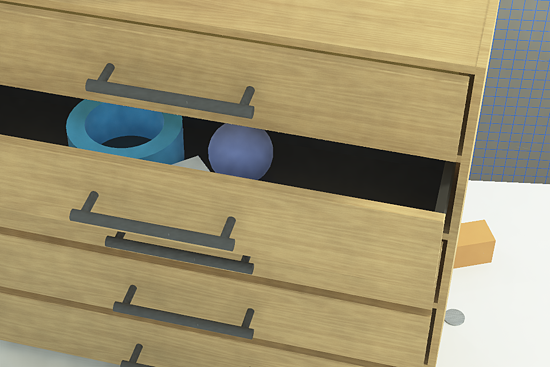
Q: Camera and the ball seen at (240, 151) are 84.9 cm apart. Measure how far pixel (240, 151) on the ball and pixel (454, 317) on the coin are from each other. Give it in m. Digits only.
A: 0.357
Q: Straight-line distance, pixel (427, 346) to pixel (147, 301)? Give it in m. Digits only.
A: 0.243
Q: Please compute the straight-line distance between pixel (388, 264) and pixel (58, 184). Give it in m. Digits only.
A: 0.246
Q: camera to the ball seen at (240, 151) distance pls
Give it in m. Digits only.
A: 0.849
